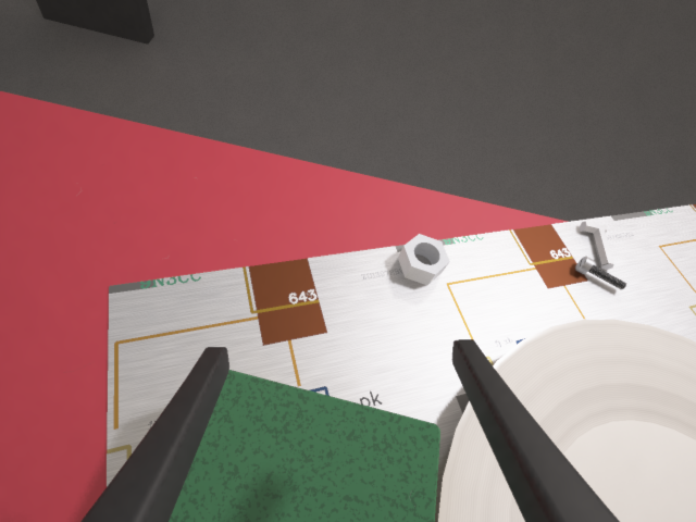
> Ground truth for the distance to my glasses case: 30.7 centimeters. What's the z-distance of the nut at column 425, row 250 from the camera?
approximately 25.5 centimeters
